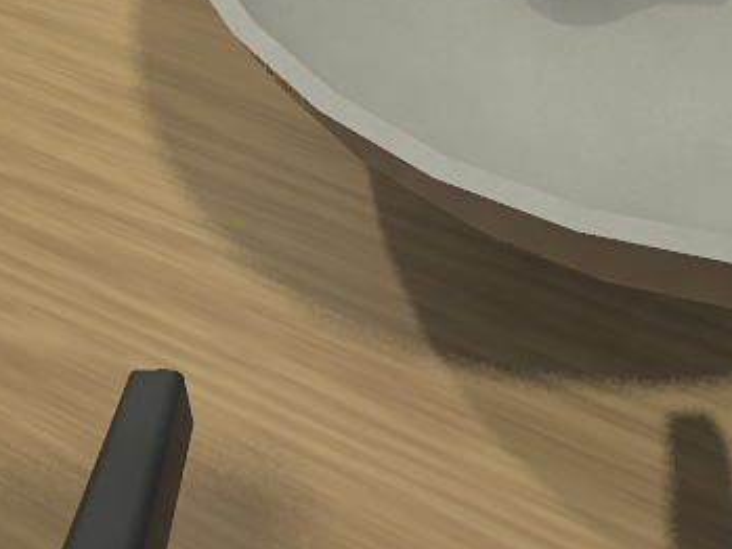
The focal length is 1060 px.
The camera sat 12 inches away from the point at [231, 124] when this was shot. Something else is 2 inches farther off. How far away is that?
14 inches.

